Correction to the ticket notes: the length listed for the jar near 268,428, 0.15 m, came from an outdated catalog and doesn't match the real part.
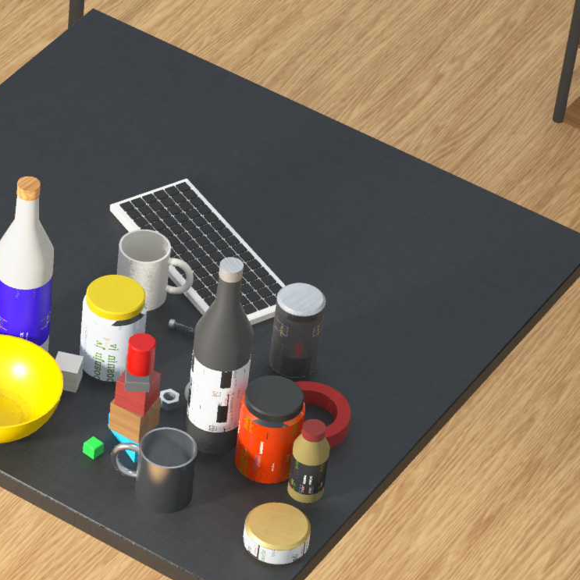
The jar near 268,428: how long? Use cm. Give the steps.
Distance ≈ 413.3 cm
Endpoints: (262, 482), (277, 376)
Apparent size = √((277 - 262)² + (482 - 376)²) = 107 px
Focal length ≈ 3160 px
Real size = distance × apparent size / focal length = 413.3 × 107 / 3160 = 14.0 cm
